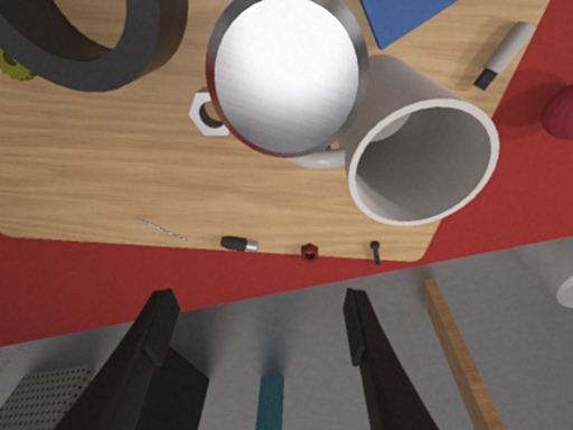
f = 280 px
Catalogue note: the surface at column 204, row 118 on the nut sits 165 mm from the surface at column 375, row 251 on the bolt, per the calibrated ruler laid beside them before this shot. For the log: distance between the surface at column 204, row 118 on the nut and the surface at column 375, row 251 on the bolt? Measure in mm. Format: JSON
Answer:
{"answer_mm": 165}
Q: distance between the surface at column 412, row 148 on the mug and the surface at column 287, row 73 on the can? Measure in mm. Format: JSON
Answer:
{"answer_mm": 108}
